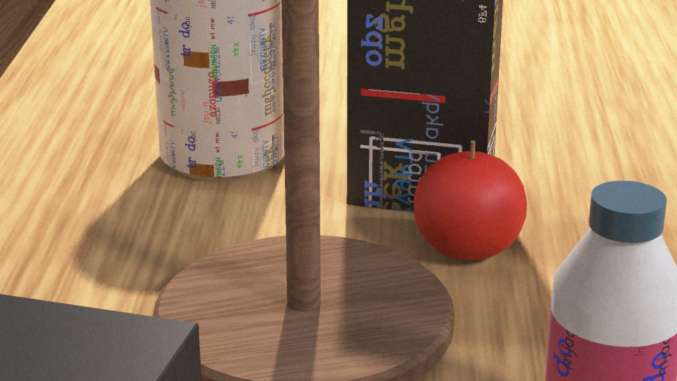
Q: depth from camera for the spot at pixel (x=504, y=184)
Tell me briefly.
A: It's roughly 75.8cm from the lens.
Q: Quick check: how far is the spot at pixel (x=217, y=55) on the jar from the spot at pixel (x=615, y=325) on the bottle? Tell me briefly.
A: Roughly 35.9cm.
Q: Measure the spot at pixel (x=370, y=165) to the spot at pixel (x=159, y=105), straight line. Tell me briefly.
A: 14.3cm
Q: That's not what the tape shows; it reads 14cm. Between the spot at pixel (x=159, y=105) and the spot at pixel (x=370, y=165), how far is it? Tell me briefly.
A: It comes to 14cm.
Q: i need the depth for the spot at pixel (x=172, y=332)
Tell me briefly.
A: The camera is 57.7cm from the spot at pixel (x=172, y=332).
